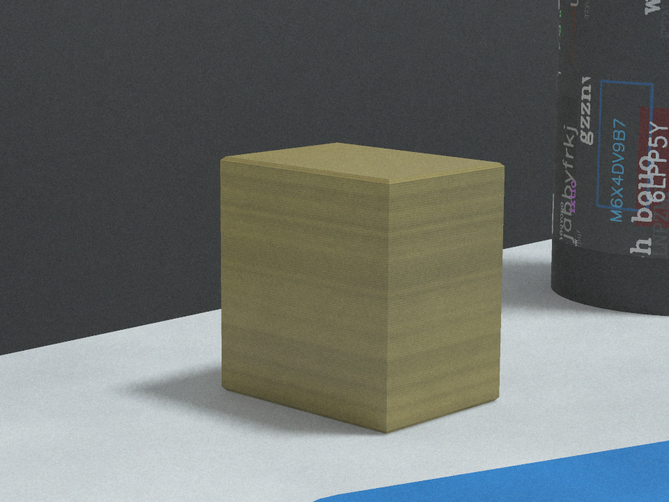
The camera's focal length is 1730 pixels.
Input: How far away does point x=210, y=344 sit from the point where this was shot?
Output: Maybe 16.2 inches.
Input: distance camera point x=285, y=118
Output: Depth: 27.6 inches.
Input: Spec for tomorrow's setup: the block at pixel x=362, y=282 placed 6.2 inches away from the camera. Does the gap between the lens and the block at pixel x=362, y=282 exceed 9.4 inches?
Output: Yes.
